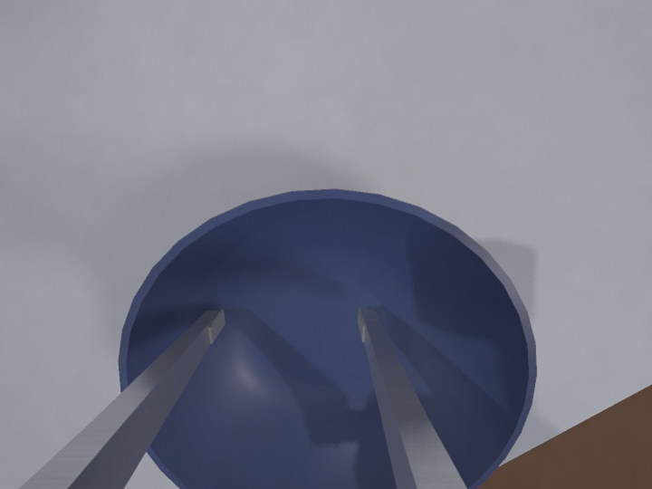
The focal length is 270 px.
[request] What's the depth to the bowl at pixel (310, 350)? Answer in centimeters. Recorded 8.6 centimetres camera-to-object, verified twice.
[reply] The camera is separated from the bowl at pixel (310, 350) by 8.6 centimetres.
